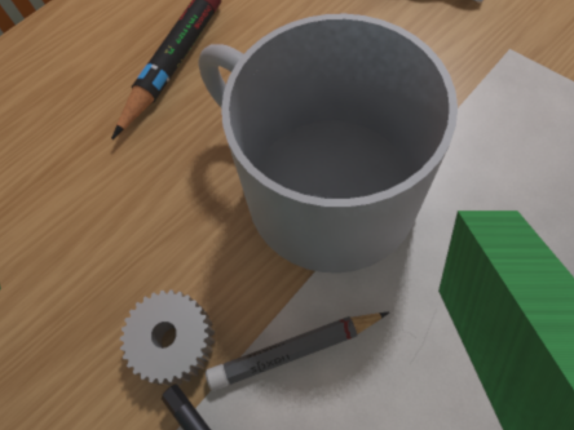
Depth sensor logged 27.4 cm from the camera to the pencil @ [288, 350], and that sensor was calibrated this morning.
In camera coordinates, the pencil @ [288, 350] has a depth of 27.4 cm.
